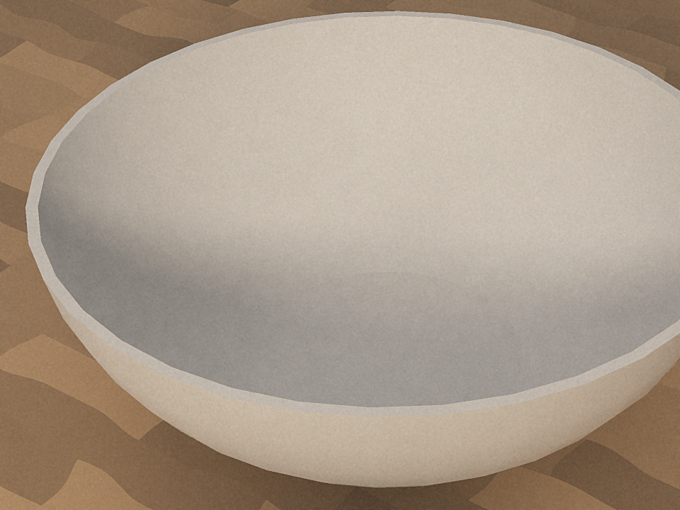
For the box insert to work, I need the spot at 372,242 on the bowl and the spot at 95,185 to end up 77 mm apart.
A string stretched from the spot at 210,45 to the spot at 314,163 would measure 47 mm.
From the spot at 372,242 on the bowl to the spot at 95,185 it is 86 mm.
